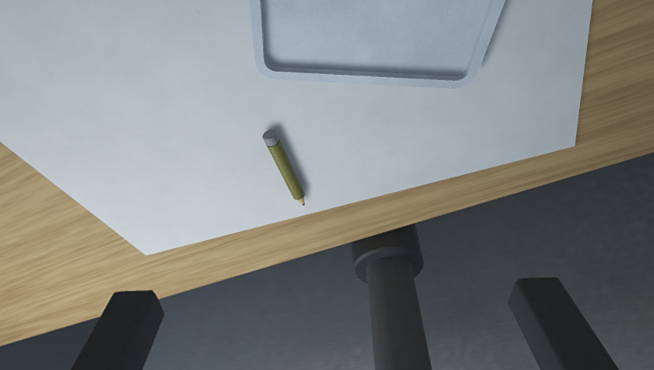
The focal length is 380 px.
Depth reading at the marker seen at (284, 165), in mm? 356
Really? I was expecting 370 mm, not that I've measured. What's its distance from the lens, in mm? 356
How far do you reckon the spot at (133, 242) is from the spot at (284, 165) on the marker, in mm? 241
